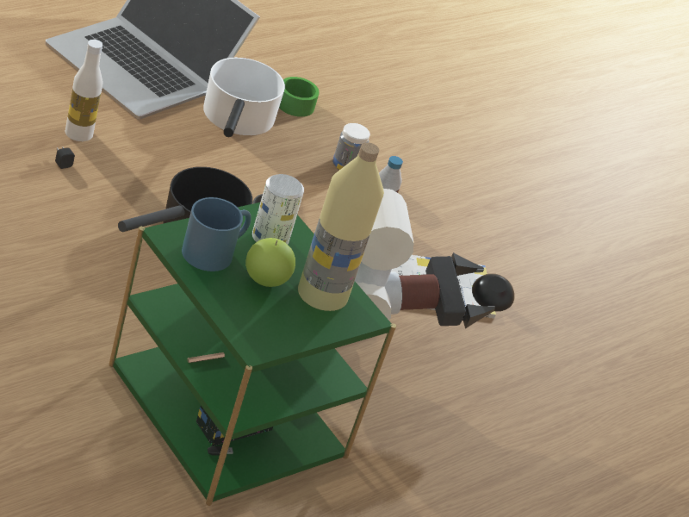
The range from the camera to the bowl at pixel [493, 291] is 3.08 m.
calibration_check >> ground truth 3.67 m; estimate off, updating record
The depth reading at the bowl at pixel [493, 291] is 3.67 m.
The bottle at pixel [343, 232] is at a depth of 3.06 m.
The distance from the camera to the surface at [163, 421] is 3.36 m.
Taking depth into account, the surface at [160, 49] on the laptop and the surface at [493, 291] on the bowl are 1.32 m apart.
